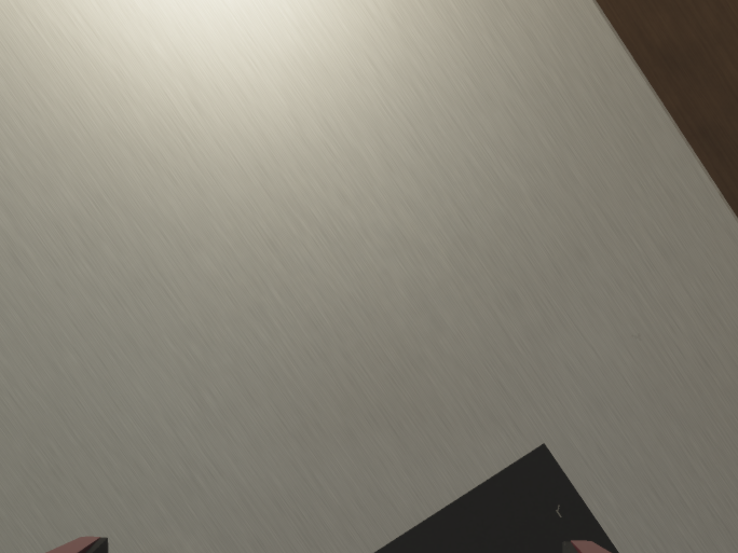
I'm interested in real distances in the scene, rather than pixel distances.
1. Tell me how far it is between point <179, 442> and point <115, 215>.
3.3 in
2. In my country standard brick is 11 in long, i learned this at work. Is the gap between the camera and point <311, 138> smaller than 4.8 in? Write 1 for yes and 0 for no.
0
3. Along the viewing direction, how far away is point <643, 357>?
7.4 in
